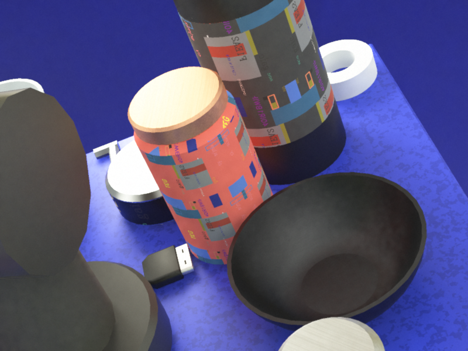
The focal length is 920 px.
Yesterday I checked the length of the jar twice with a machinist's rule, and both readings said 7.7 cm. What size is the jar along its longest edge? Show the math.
Real size ≈ 7.7 cm (as stated)
So the length is 7.7 cm.
